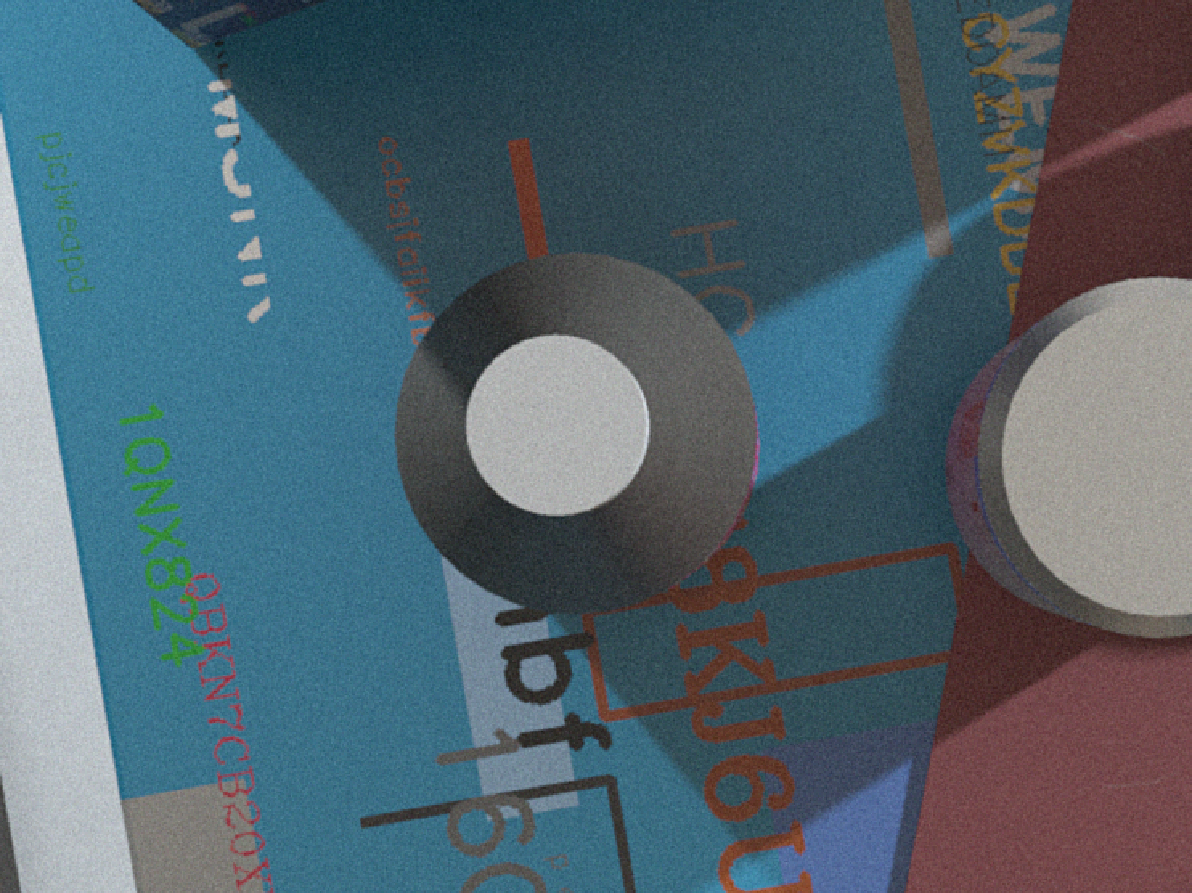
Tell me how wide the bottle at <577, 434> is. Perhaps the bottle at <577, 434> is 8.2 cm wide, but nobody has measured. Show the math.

Distance ~ 59.1 cm
Edges: (413, 508), (738, 358)
Size in pixels = sqrt((738 - 413)**2 + (508 - 358)**2) = 358 px
Focal length ~ 3250 px
Actual size = distance * size in pixels / focal length = 59.1 * 358 / 3250 = 6.5 cm
